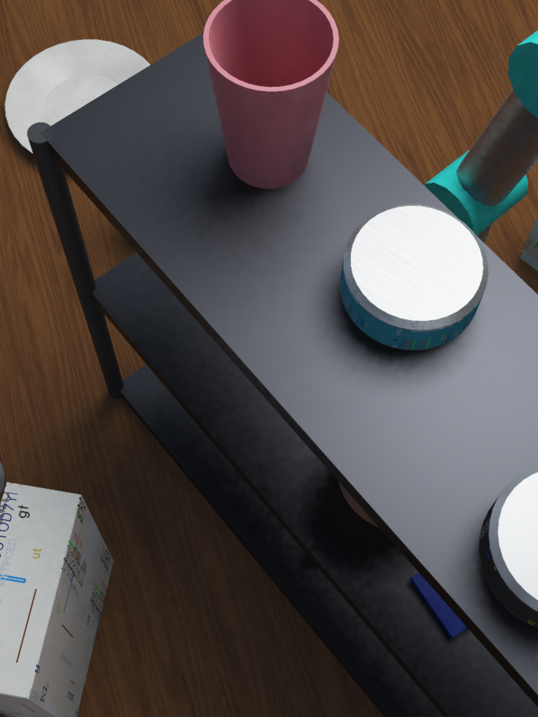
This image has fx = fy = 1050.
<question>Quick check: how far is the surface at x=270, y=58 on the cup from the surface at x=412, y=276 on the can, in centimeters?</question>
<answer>~16.4 cm</answer>
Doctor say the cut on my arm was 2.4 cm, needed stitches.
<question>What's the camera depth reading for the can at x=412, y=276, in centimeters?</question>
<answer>~60.8 cm</answer>
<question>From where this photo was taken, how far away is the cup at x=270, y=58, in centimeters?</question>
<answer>~64.4 cm</answer>
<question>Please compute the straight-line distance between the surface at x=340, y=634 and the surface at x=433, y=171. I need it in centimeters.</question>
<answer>~53.7 cm</answer>
